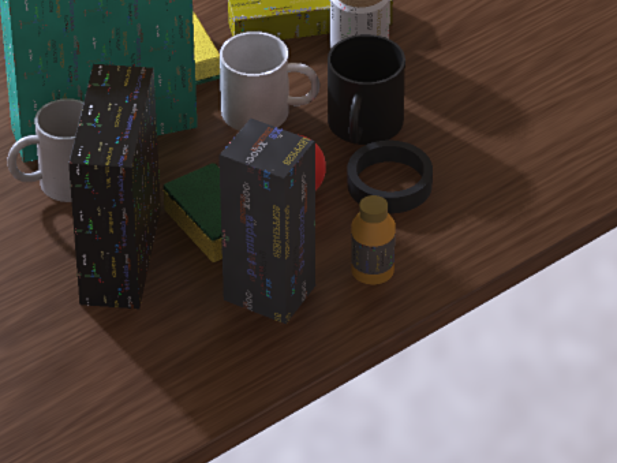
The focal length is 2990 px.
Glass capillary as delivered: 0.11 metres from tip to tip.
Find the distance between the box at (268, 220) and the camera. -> Its depth is about 3.1 metres.
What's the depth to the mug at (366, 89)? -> Maybe 3.34 metres.
